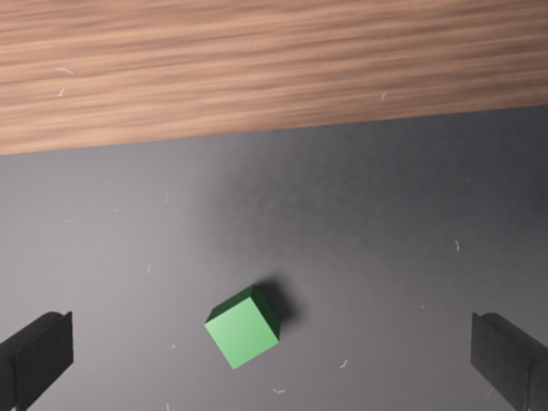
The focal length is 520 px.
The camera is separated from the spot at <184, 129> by 0.219 metres.
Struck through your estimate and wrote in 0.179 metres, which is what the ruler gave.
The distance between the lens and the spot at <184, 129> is 0.179 metres.
